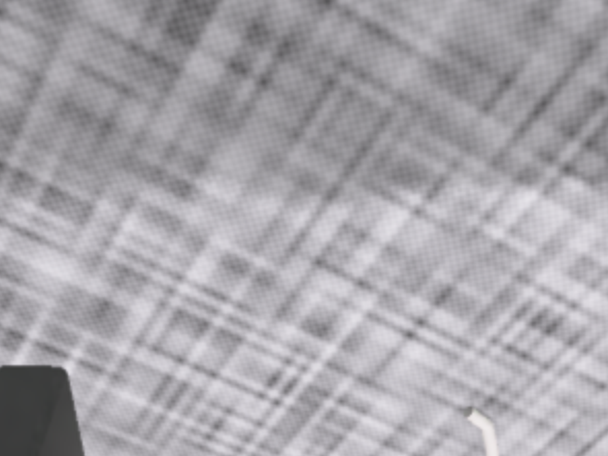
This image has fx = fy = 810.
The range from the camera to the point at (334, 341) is 7.8 in.
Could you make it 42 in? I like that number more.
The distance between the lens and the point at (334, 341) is 7.8 in.
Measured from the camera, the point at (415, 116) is 6.5 in away.
